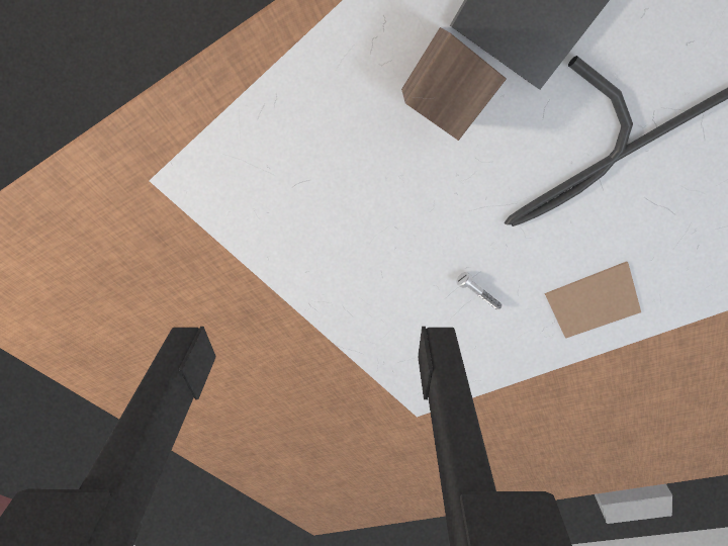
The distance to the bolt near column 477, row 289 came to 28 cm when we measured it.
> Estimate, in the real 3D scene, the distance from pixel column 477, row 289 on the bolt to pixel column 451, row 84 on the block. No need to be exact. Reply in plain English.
I get 16 cm.
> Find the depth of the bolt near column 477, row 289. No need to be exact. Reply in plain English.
It's 28 cm away.
